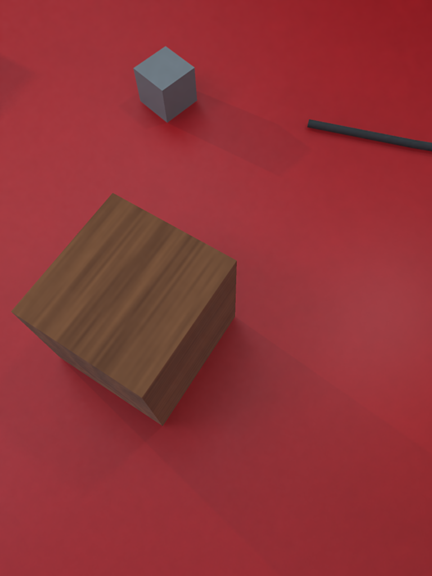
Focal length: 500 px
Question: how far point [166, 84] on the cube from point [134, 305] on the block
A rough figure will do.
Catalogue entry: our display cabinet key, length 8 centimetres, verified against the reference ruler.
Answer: My estimate is 15 centimetres.

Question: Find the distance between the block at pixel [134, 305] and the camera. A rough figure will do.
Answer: 18 centimetres, roughly.

